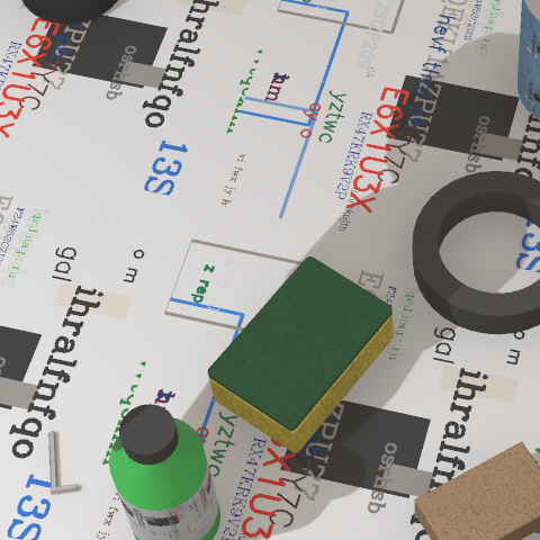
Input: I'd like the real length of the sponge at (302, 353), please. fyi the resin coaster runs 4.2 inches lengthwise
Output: The longest visible dimension of the sponge at (302, 353) is 4.2 inches.
